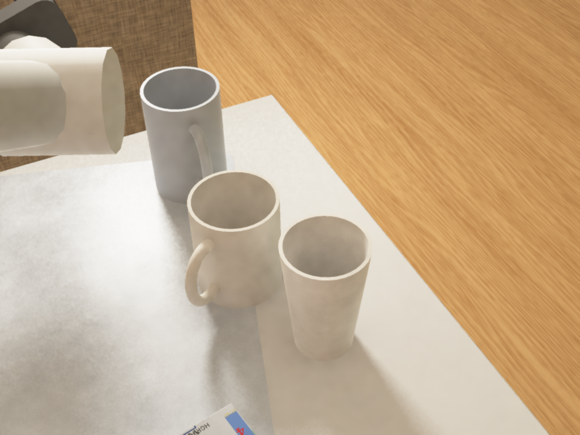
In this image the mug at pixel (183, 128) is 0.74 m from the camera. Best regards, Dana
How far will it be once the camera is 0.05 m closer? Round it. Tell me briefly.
That comes to 0.69 m.
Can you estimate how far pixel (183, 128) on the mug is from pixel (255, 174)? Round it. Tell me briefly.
Pixel (183, 128) on the mug and pixel (255, 174) are 0.1 m apart.
